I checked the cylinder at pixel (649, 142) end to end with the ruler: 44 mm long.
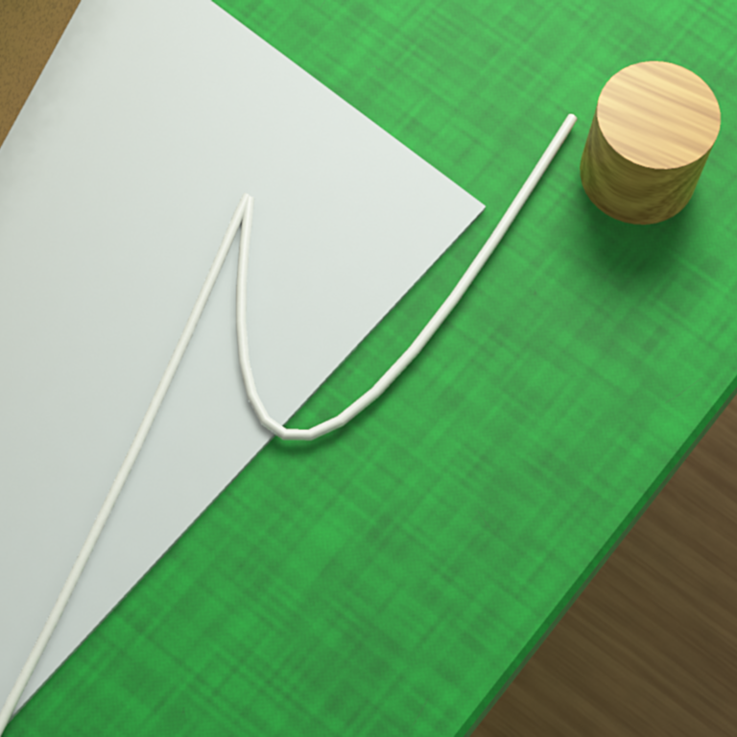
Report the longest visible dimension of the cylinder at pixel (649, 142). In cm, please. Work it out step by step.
Actual span ≈ 4.4 cm (from the question)
No estimate is needed, so the answer is 4.4 cm.
